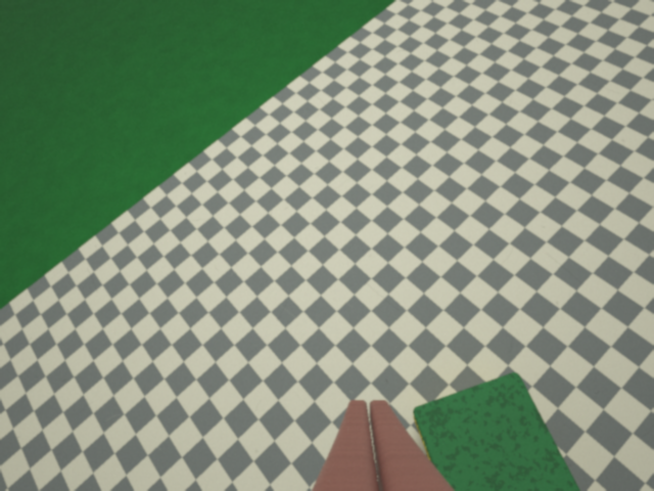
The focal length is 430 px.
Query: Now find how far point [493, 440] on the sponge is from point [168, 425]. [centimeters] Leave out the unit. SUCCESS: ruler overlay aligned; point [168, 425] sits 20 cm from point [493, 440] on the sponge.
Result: 20
